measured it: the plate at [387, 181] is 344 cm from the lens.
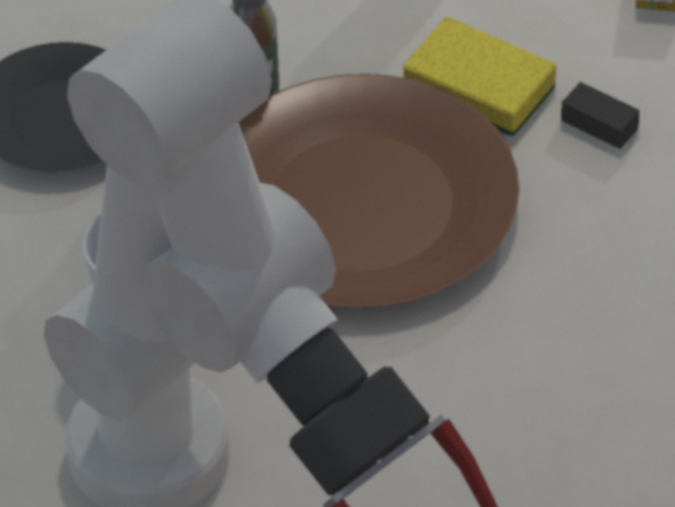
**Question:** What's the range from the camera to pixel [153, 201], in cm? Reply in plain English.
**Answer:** It's 293 cm away.

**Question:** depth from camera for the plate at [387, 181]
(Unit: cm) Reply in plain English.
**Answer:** 344 cm from the camera.

